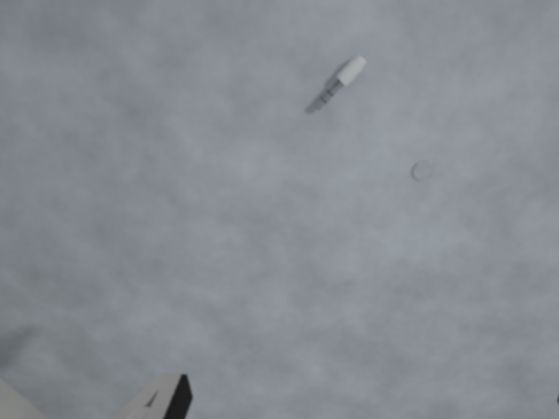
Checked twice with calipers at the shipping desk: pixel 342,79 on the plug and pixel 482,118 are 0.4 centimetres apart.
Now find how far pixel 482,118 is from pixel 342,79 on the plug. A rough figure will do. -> That 0.4 centimetres doesn't fit this picture. I'd estimate 12 centimetres.
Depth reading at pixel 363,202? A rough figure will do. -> 40 centimetres
